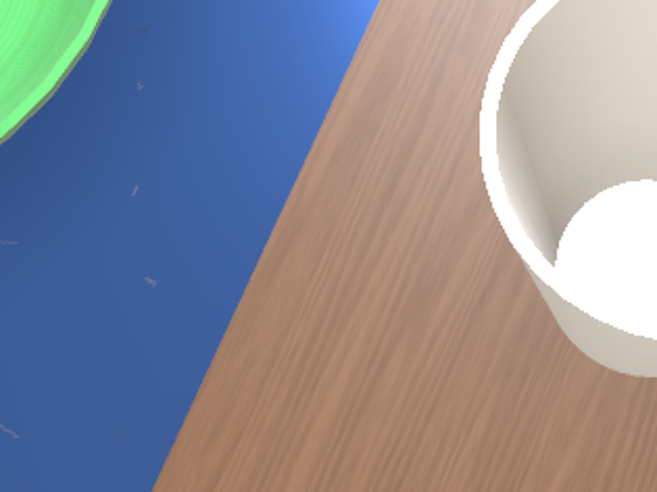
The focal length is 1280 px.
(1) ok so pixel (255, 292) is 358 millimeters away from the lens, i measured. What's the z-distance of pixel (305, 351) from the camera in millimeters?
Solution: 351 millimeters.
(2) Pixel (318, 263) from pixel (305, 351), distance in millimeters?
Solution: 25 millimeters.
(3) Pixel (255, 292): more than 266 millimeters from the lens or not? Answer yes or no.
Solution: Yes.
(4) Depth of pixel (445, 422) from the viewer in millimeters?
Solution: 340 millimeters.
